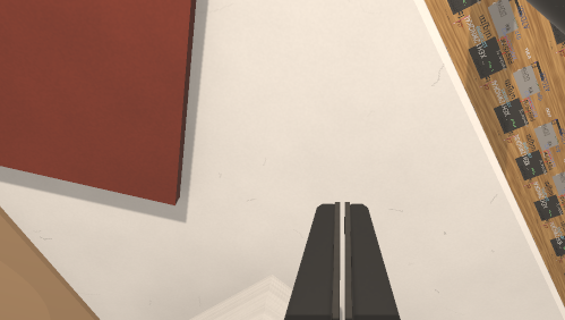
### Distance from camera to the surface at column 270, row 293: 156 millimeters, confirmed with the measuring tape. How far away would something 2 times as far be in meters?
0.312 m

